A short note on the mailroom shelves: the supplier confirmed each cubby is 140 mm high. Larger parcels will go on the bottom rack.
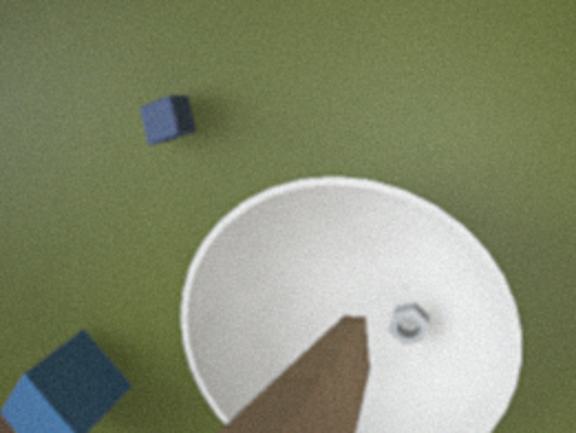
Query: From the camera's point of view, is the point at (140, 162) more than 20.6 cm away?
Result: Yes.
